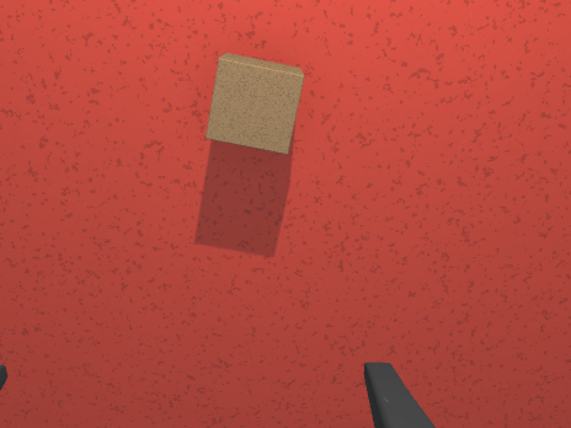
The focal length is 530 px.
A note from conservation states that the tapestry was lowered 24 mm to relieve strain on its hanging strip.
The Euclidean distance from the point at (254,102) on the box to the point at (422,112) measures 154 mm.
